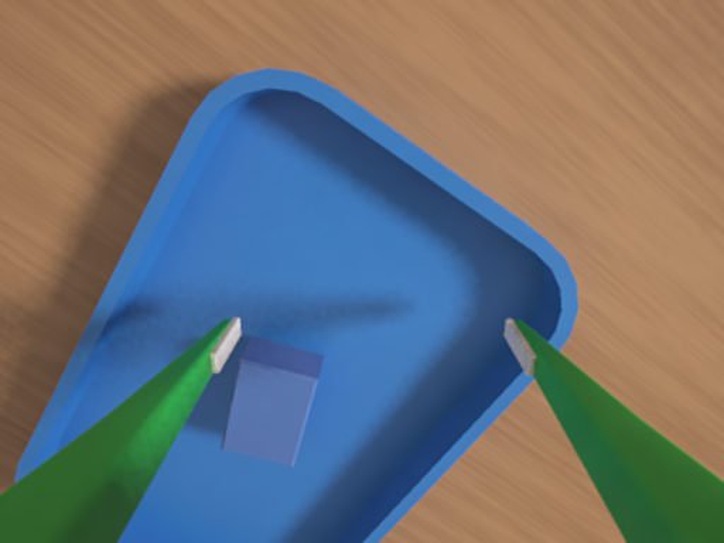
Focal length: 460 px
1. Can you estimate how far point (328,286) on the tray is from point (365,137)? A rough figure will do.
0.05 metres.
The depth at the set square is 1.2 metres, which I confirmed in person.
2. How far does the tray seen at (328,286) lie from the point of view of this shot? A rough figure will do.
0.15 metres.
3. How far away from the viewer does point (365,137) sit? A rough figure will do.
0.13 metres.
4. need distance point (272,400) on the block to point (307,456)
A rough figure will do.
0.04 metres.
